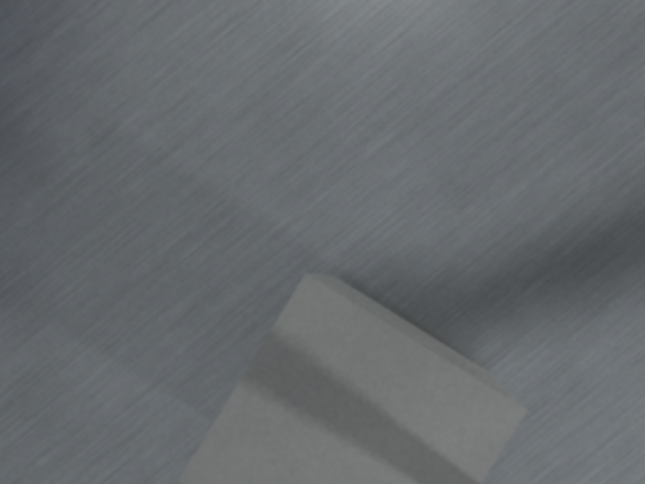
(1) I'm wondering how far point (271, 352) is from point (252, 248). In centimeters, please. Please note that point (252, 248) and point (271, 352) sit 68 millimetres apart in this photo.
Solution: 6.8
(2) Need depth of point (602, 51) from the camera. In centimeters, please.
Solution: 20.4
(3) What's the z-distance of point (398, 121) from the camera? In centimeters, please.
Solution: 21.1
